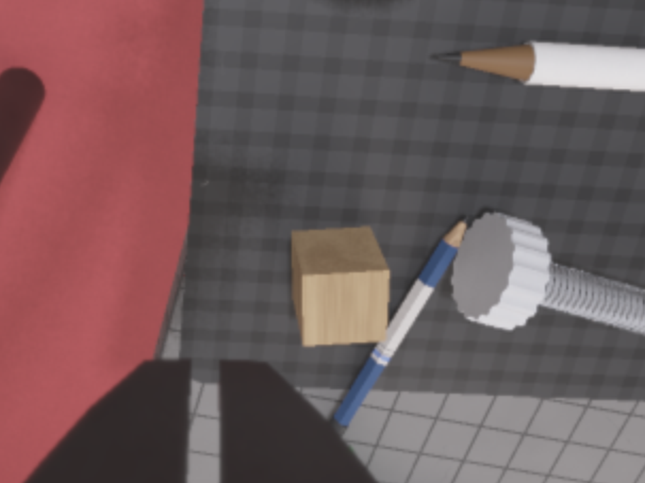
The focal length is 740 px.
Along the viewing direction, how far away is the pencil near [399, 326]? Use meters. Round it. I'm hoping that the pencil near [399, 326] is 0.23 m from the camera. 0.37 m
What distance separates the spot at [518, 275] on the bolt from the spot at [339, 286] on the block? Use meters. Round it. 0.07 m
